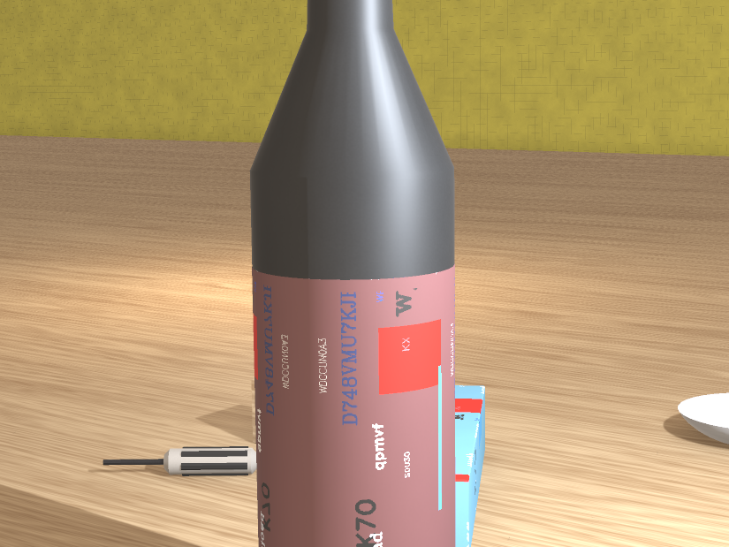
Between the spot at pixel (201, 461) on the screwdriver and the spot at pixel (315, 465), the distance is 10.8 inches.
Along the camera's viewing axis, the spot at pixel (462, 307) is 50.4 inches out.
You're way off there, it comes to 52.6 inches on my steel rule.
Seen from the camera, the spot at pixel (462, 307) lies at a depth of 52.6 inches.
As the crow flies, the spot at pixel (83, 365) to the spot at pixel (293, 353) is 24.2 inches.
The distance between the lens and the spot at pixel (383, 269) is 20 inches.
